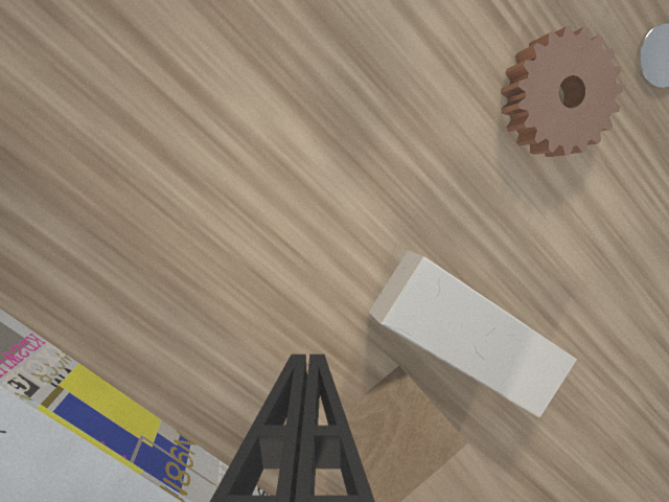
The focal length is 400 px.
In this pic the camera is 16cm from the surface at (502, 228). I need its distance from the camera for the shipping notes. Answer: The surface at (502, 228) is at a depth of 16cm.
